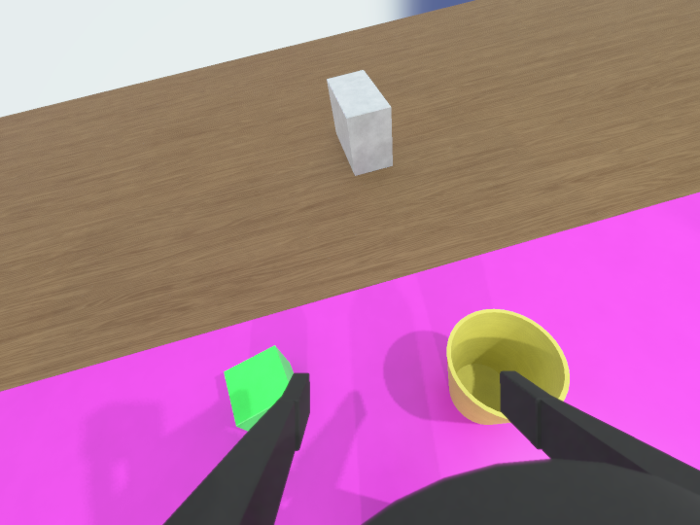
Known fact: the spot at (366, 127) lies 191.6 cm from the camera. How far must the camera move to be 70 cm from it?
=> 121.6 cm
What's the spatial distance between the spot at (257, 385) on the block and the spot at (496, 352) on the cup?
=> approximately 24.5 cm
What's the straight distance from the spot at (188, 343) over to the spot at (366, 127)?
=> approximately 181.8 cm
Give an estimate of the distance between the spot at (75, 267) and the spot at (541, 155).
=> approximately 318.7 cm
